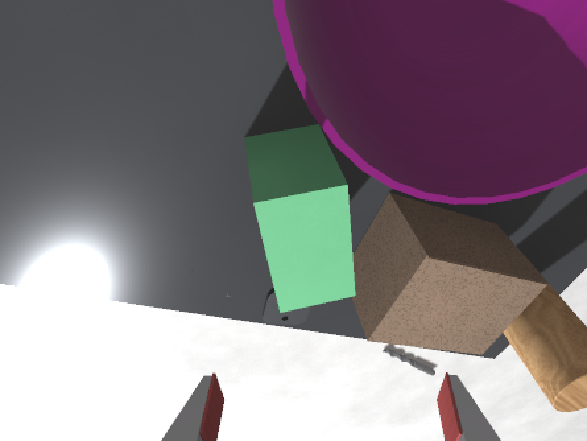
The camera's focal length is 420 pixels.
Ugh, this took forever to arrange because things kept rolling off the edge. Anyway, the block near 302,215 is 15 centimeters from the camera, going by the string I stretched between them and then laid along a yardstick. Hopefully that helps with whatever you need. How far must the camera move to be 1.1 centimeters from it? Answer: 13.9 centimeters
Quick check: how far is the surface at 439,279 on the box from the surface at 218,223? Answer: ~10.8 centimeters
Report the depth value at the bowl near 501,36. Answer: ~16.9 centimeters
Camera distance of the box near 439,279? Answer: ~18.2 centimeters
